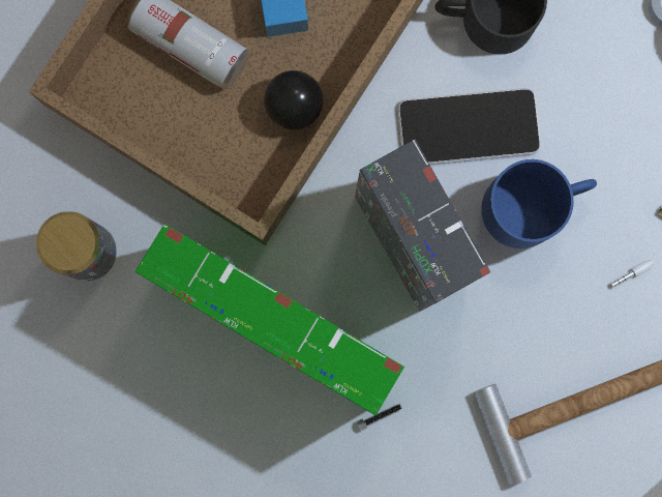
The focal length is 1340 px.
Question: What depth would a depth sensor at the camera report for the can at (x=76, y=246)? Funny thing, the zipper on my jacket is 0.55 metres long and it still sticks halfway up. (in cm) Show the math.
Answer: Physical size ~ 6.2 cm
Edge pixels: (63, 273), (90, 219)
Size in pixels = sqrt((90 - 63)**2 + (273 - 219)**2) = 60 px
Depth = focal length * physical size / size in pixels = 1340 * 6.2 / 60 = 138.5 cm
